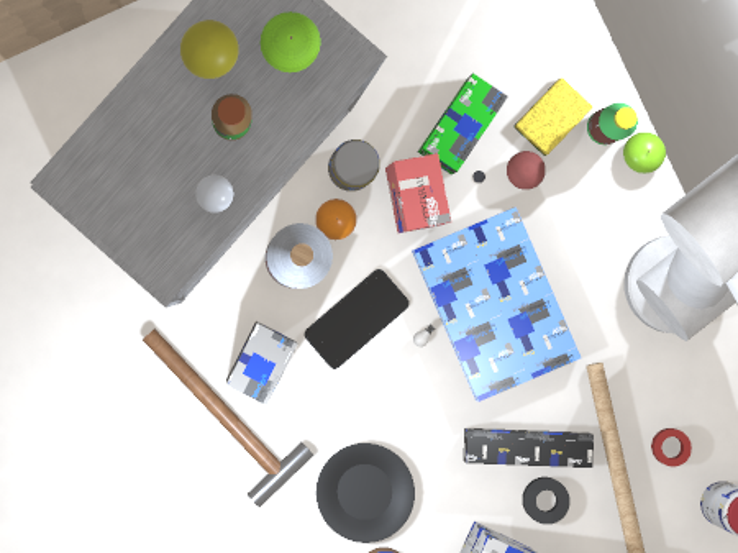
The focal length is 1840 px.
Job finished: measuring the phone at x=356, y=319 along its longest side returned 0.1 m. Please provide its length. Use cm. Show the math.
Real span = 10.0 cm (your figure)
Answer: 10.0 cm
